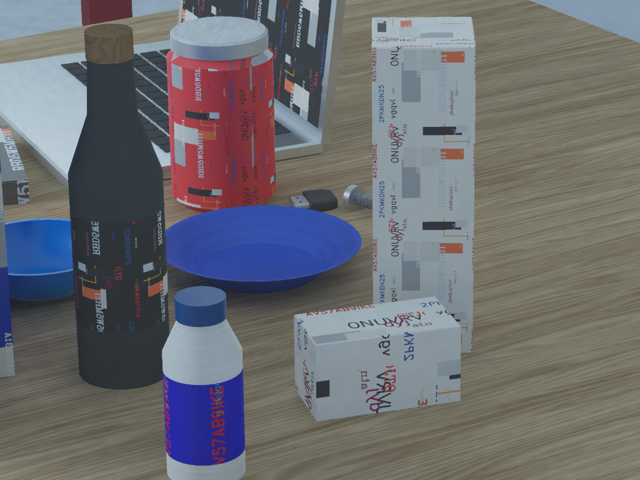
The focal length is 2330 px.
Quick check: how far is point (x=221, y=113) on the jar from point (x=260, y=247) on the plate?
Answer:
0.11 meters
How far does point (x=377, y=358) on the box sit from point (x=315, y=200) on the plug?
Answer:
0.36 meters
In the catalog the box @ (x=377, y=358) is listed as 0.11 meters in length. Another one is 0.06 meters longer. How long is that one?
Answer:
0.17 meters
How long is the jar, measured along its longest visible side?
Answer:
0.15 meters
